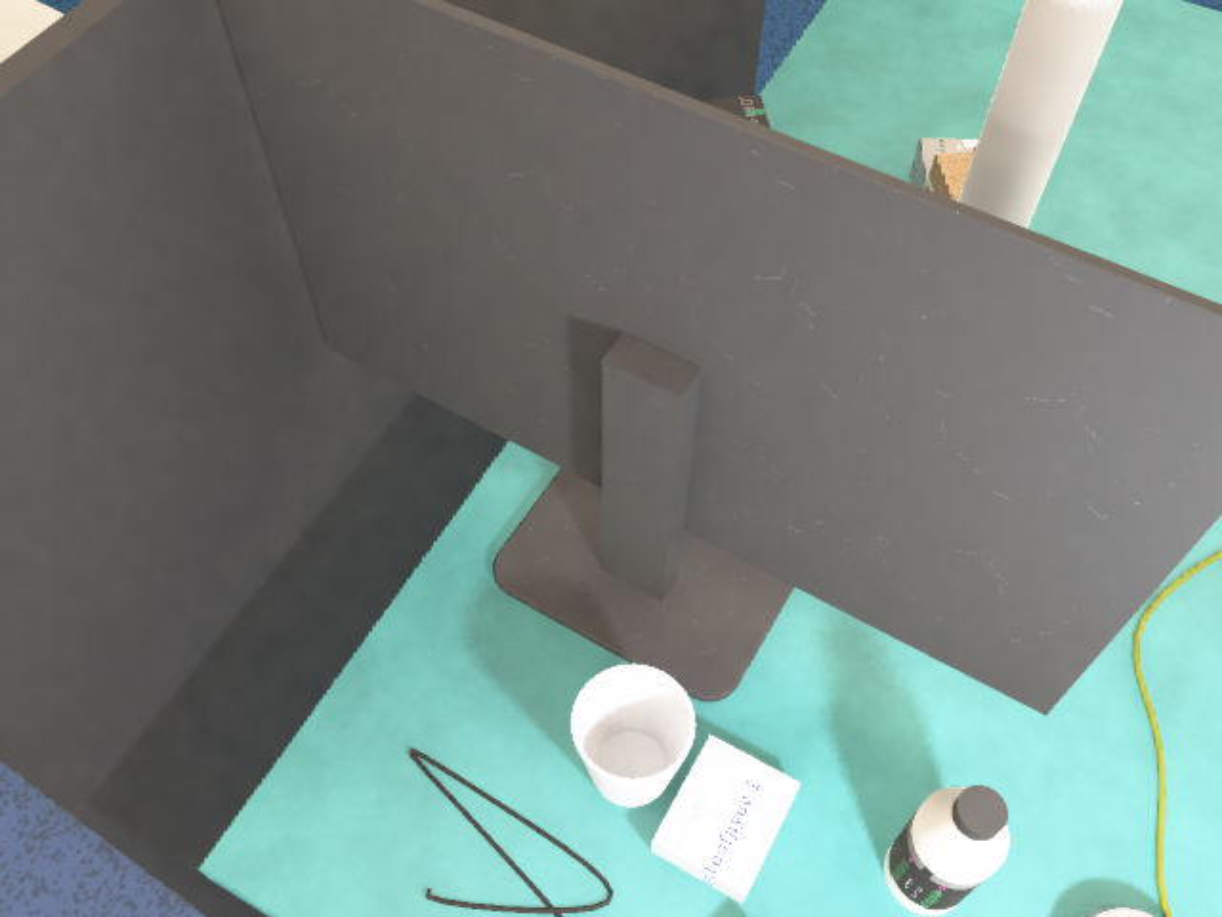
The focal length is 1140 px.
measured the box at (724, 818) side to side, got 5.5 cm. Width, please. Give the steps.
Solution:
Physical span ≈ 5.5 cm (as stated)
No estimate is needed, so the answer is 5.5 cm.
